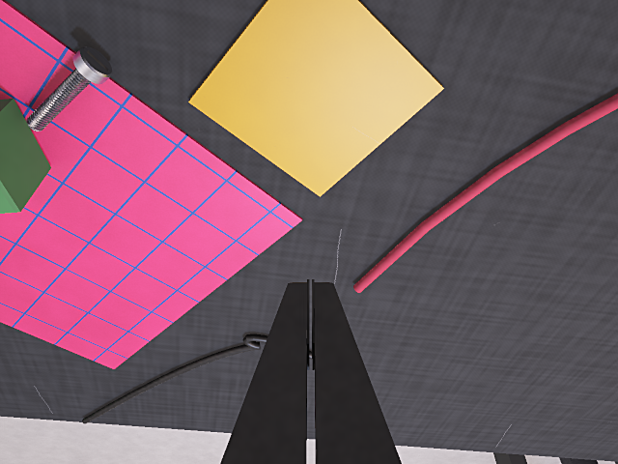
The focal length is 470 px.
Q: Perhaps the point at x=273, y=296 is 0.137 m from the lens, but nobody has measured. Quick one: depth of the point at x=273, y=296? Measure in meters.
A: approximately 0.32 m
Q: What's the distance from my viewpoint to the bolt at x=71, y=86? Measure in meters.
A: approximately 0.207 m
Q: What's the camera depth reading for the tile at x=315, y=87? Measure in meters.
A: approximately 0.218 m
